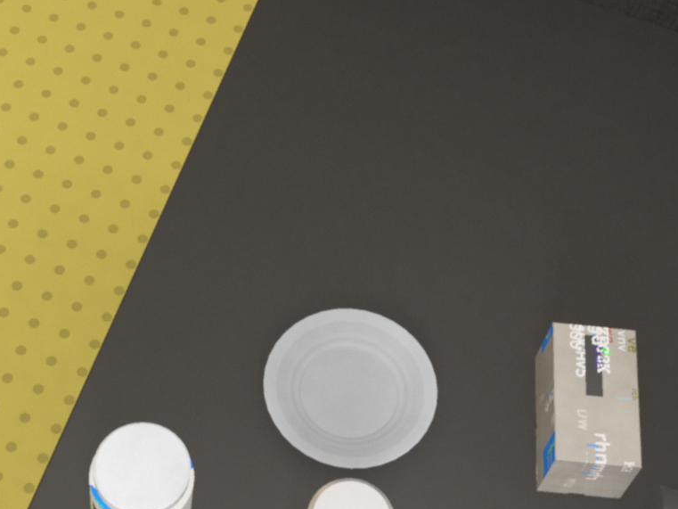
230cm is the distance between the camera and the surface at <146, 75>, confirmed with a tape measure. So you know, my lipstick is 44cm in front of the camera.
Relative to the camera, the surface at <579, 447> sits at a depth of 134cm.
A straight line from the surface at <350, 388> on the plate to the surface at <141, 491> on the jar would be 24cm long.
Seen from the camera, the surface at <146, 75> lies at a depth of 230cm.
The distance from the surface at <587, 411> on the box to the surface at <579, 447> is 3cm.
